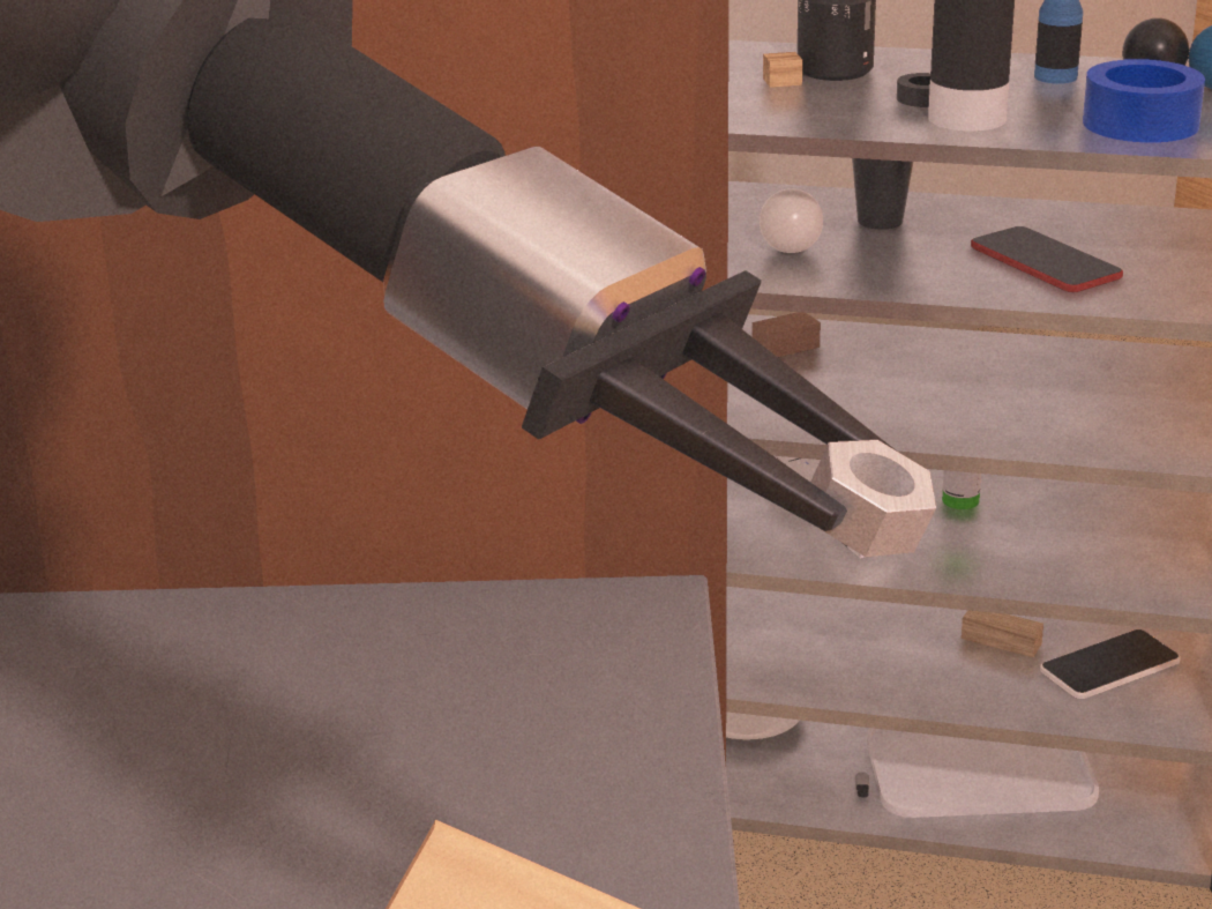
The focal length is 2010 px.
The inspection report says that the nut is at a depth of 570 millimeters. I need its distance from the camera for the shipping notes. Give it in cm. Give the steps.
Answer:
Depth ~ 57.0 cm, as given
There's nothing to calculate: the depth is 57.0 cm.
